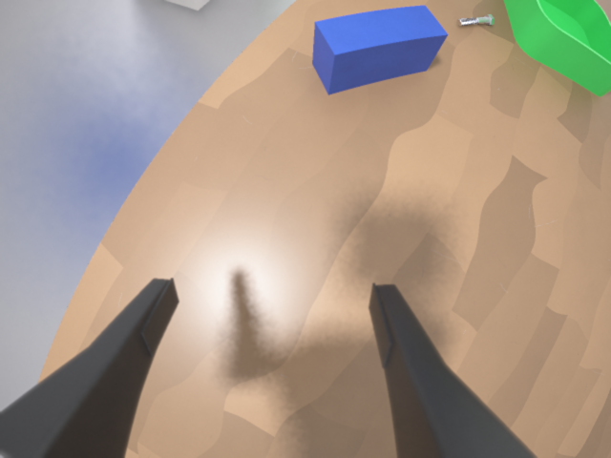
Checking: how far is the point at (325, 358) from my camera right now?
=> 6 inches
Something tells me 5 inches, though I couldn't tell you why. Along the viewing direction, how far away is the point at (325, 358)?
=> 6 inches
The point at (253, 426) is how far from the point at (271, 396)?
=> 0.9 inches
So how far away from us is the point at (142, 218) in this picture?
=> 6.4 inches
